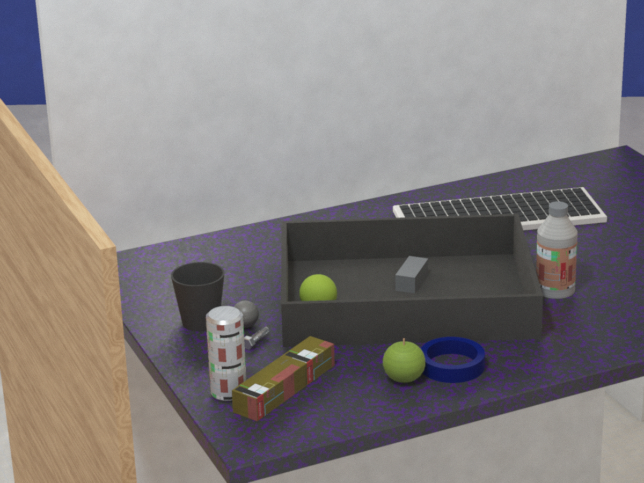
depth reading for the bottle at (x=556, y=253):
266 cm.
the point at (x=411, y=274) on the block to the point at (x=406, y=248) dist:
12 cm.
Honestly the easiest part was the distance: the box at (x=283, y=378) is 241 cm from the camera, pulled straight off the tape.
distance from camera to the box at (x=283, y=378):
241 cm.
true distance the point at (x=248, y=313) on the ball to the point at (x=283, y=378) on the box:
22 cm.
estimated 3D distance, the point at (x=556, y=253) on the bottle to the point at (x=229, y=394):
60 cm.
